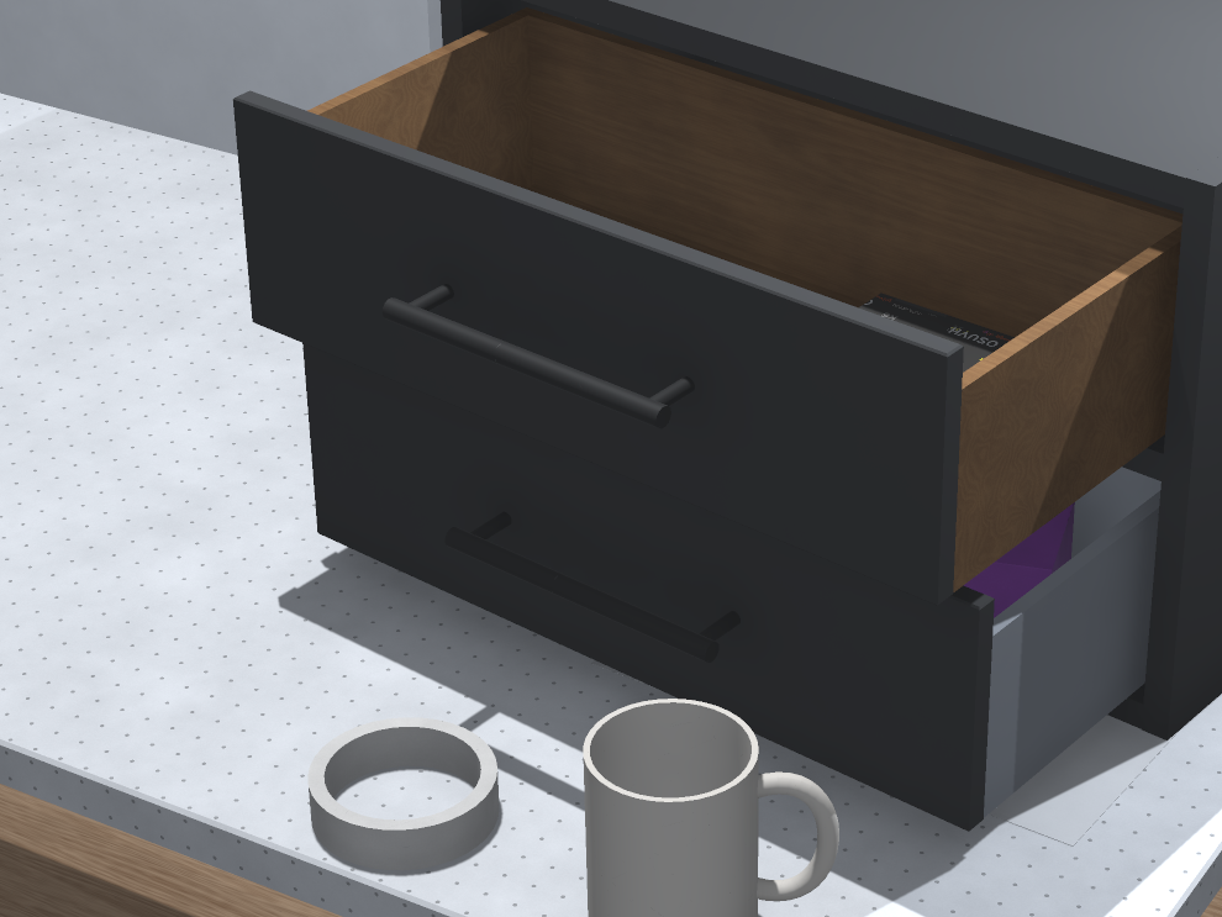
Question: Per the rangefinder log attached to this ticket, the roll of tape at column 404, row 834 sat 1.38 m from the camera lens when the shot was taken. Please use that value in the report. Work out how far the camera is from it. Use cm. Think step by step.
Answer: Distance ≈ 138.0 cm (as stated)
So the depth is 138.0 cm.
